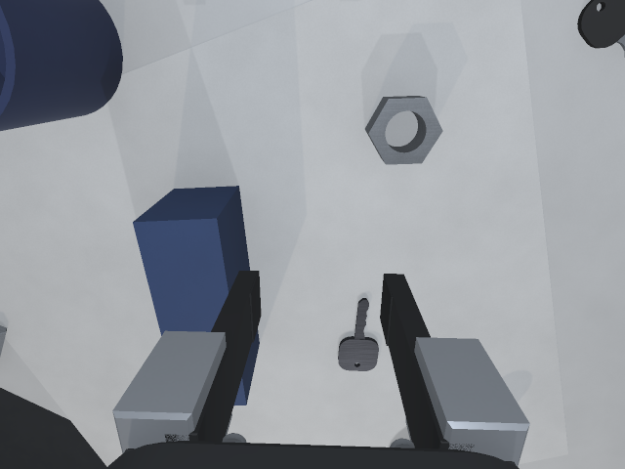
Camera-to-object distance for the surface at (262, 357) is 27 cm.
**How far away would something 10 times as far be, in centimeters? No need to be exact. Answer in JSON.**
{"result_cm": 270}

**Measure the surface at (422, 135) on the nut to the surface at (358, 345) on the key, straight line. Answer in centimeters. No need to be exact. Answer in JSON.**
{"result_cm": 14}

